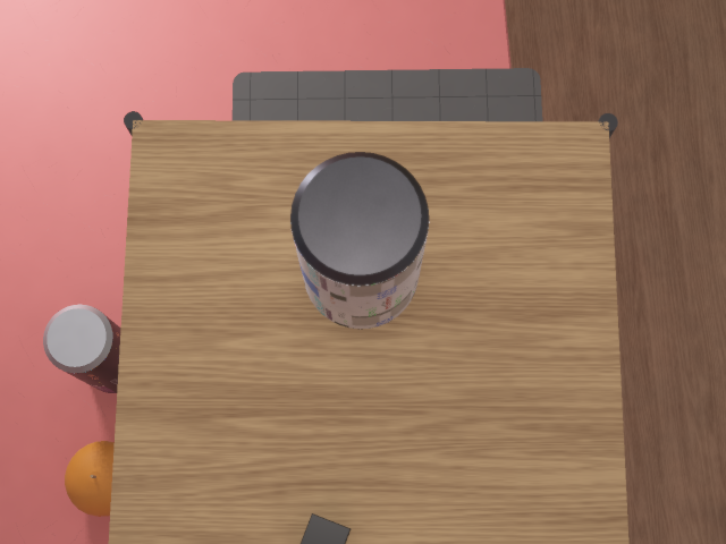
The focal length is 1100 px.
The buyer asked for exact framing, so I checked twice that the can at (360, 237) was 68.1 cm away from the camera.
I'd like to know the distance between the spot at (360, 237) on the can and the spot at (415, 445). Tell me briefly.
I get 20.3 cm.
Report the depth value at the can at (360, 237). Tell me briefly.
It's 68.1 cm away.
